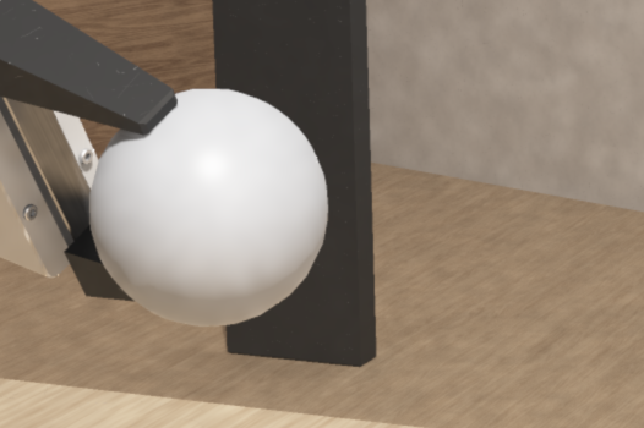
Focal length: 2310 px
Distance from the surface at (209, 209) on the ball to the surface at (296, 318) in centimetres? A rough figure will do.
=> 289 centimetres
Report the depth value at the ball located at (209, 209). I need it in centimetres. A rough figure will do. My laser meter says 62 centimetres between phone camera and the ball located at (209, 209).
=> 62 centimetres
